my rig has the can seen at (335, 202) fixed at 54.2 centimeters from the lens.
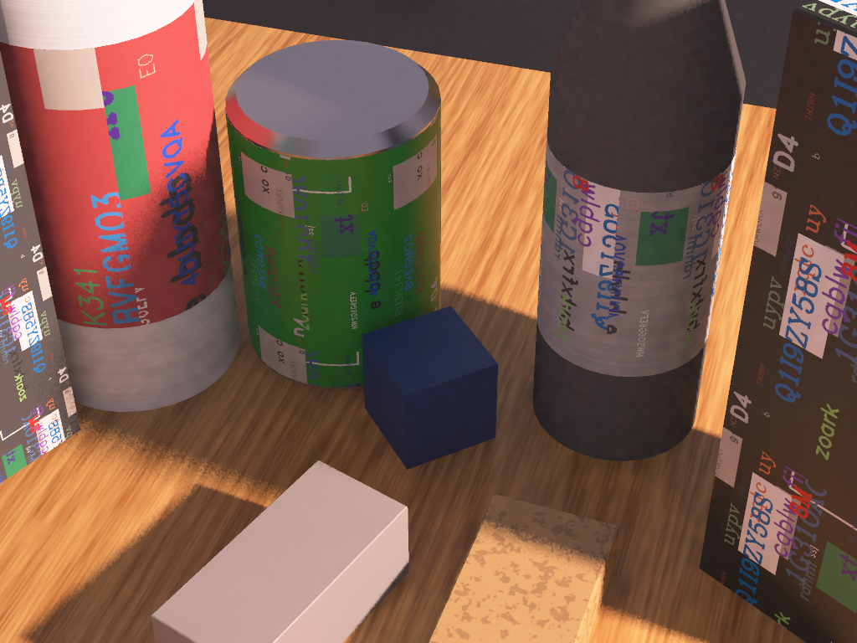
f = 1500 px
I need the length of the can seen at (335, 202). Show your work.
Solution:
Distance from the camera = 54.2 cm (as stated)
Edges: (333, 40), (333, 389)
Apparent span = 389 - 40 = 349 px
Real span = distance from the camera × apparent span / focal length = 54.2 × 349 / 1500 = 12.6 cm
